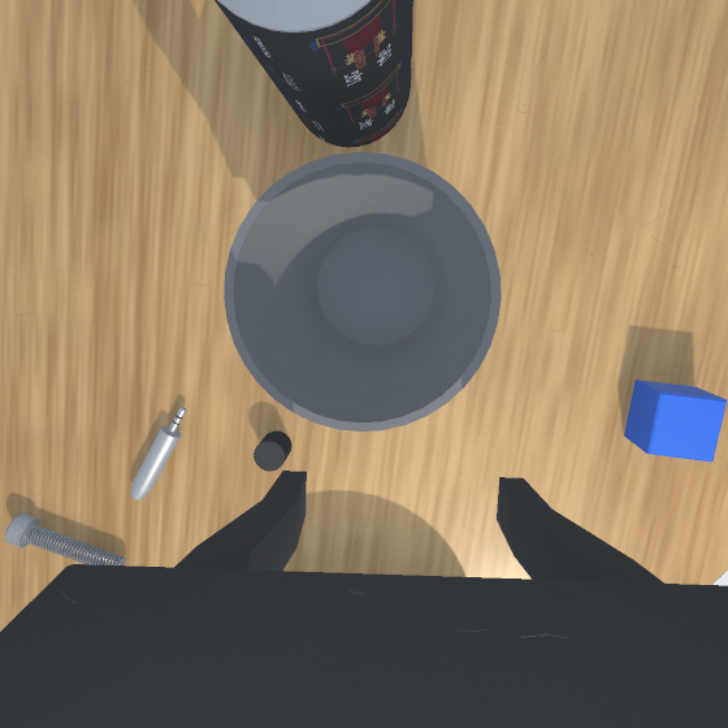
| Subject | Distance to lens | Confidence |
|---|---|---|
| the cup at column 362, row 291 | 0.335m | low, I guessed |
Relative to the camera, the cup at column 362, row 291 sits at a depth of 0.26m.
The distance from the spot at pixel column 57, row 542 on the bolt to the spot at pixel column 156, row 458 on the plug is 0.072m.
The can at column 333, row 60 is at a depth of 0.146m.
